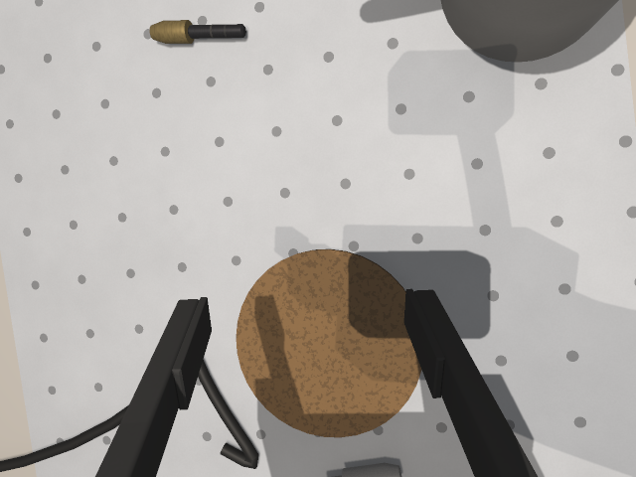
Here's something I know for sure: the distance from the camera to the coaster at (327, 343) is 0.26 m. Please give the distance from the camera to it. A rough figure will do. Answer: 0.26 m
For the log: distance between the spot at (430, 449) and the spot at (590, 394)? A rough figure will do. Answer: approximately 0.09 m
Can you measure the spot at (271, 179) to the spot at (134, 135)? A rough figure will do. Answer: approximately 0.09 m
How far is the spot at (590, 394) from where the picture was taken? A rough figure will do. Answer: approximately 0.24 m
